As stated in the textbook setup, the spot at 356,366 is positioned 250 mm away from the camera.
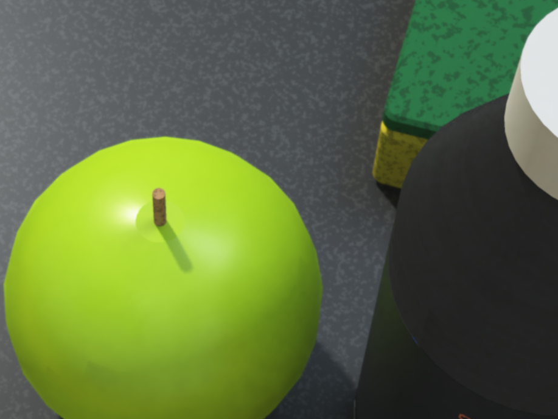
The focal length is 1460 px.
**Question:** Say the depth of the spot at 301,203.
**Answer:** 266 mm

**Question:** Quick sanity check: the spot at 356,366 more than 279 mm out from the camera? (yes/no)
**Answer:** no

